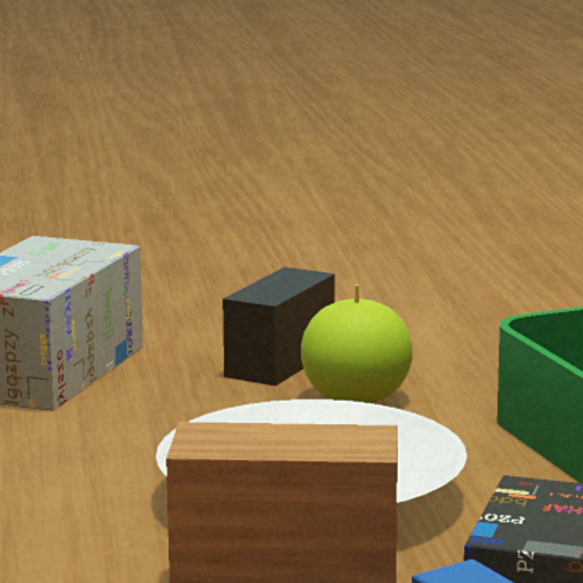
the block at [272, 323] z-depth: 1.124 m
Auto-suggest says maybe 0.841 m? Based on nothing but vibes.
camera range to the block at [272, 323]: 1.124 m
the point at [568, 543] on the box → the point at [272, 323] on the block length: 0.317 m
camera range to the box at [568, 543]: 0.851 m
